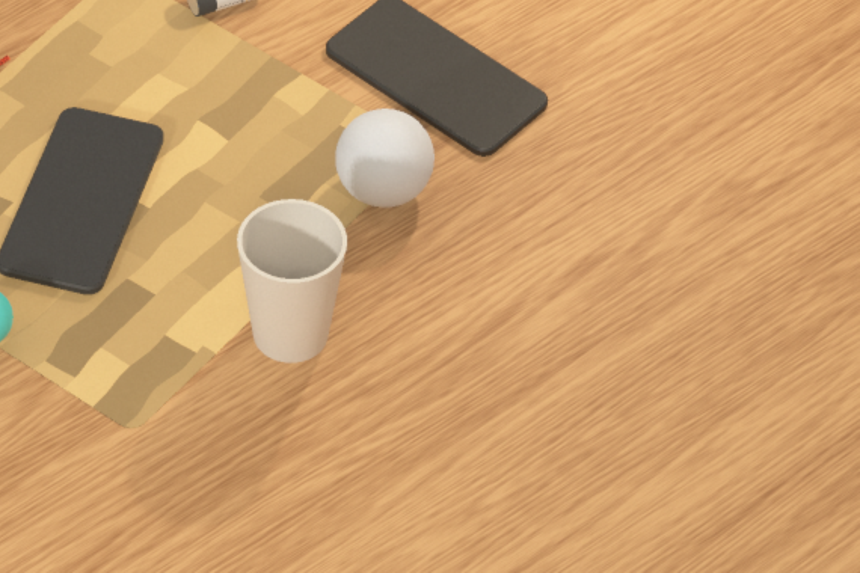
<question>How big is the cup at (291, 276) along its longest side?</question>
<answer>0.3 feet</answer>
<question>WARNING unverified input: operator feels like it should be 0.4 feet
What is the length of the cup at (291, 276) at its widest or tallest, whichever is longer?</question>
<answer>0.3 feet</answer>
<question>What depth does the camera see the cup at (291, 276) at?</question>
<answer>8.9 feet</answer>
